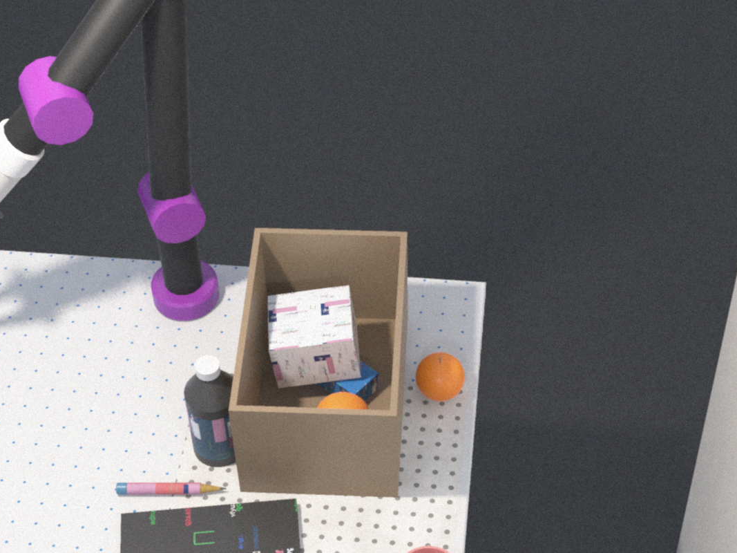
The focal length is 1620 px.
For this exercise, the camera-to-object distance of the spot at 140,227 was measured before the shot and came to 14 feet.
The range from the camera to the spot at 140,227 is 14 feet.
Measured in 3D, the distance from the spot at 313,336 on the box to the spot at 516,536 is 4 feet.
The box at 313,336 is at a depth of 9 feet.
